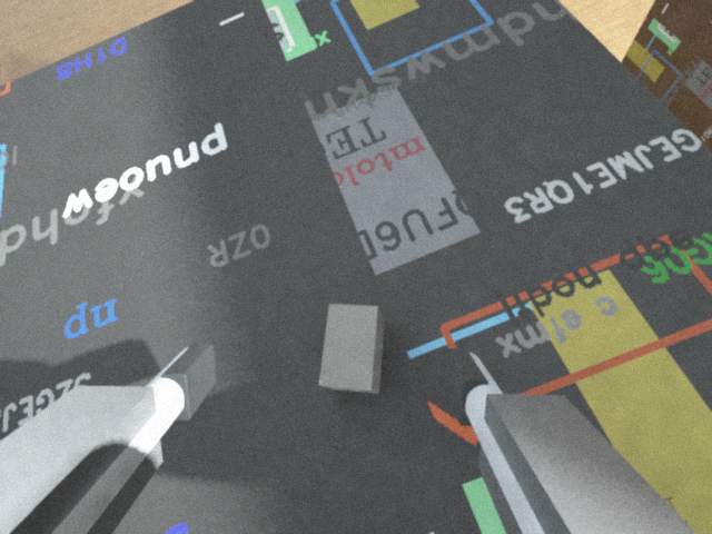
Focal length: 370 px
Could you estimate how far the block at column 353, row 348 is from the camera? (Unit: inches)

5.9

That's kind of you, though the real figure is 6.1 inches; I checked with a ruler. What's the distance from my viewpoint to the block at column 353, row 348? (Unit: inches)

6.1

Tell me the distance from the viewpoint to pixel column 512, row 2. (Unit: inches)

9.7

